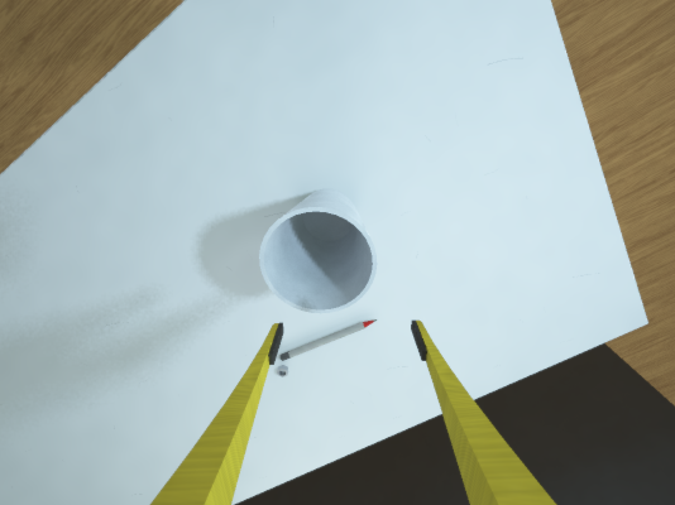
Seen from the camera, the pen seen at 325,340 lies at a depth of 36.9 cm.
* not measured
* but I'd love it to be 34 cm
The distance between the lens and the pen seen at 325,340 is 36.9 cm.
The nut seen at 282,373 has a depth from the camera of 39.8 cm.
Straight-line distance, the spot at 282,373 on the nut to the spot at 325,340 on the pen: 7.9 cm.
